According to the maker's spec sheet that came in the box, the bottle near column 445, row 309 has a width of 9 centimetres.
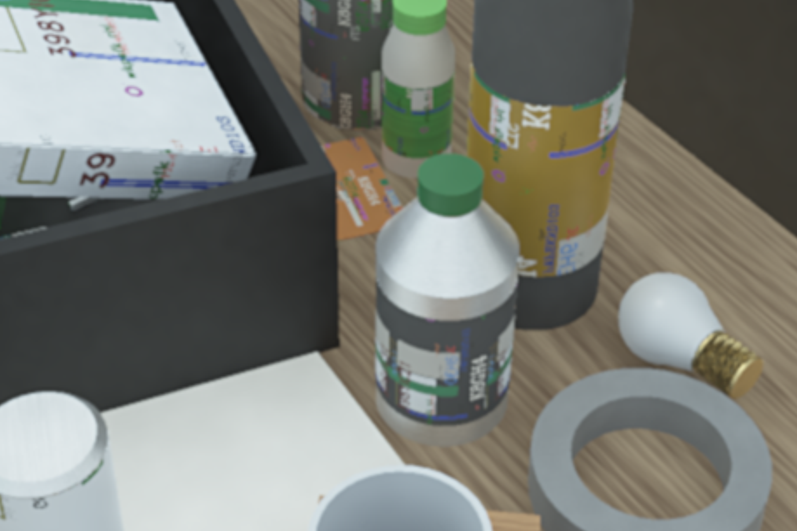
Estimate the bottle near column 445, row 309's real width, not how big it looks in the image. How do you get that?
Real span ≈ 9.0 cm (from the question)
No estimate is needed, so the answer is 9.0 cm.
